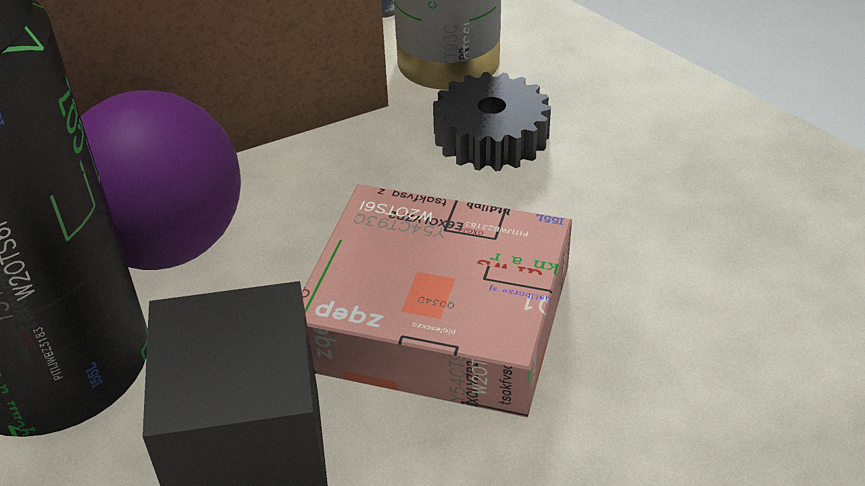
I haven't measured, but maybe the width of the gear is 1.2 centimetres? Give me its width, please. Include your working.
Depth ≈ 45.0 cm
Opposite edges: (434, 121), (549, 121)
Apparent span = 549 - 434 = 115 px
Focal length ≈ 1050 px
Physical span = depth · apparent span / focal length = 45.0 · 115 / 1050 = 4.9 cm
